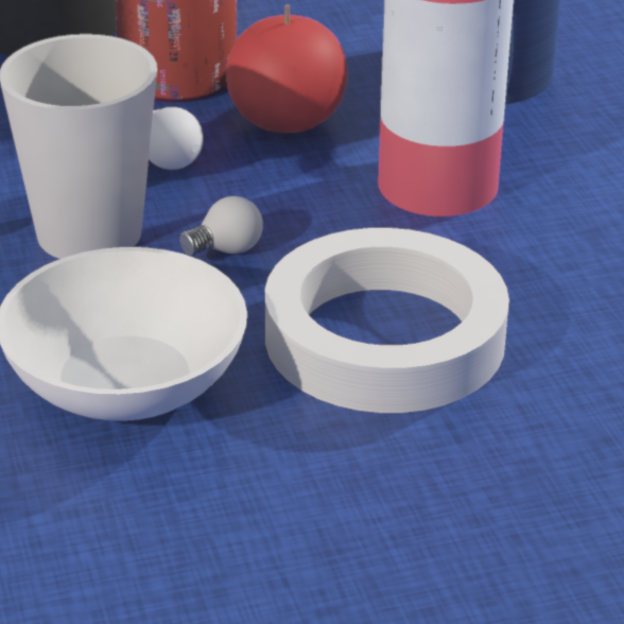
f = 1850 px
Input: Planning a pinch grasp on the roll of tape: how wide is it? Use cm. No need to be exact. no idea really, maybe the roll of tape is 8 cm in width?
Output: 10 cm
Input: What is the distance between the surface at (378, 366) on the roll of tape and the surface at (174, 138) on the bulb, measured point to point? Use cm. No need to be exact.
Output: 21 cm
